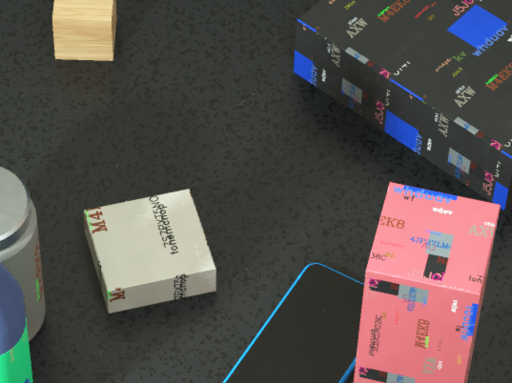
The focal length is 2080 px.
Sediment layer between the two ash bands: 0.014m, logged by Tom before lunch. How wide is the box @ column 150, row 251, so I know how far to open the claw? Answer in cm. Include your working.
Distance: about 148.6 cm
Endpoints: (93, 262), (205, 238)
Apparent size = sqrt((205 - 93)^2 + (262 - 238)^2) = 115 px
Actual size = distance * apparent size / focal length = 148.6 * 115 / 2080 = 8.2 cm
